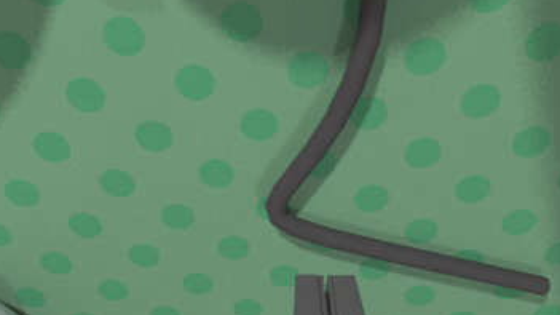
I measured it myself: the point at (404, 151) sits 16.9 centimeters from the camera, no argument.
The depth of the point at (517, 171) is 17.4 centimeters.
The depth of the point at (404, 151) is 16.9 centimeters.
